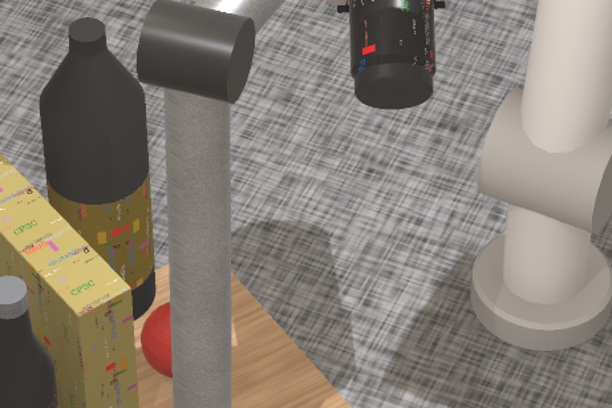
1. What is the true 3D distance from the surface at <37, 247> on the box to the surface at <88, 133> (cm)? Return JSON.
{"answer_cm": 11}
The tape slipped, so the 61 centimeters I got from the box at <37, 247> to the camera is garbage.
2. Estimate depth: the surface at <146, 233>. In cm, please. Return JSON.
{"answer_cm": 211}
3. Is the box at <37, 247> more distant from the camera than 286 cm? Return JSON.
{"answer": false}
